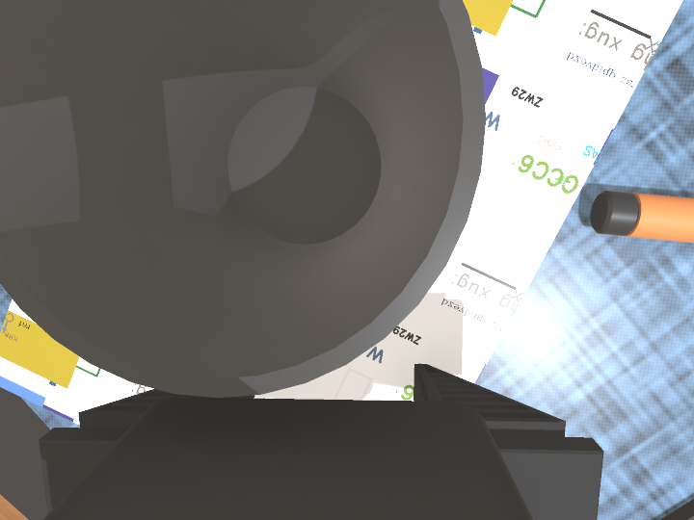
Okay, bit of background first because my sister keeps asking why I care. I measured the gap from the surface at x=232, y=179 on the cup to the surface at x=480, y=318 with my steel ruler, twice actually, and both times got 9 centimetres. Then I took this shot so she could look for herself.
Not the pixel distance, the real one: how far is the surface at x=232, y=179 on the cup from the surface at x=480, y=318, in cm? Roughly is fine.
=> 9 centimetres
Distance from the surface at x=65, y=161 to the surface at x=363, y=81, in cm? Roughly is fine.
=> ~7 centimetres
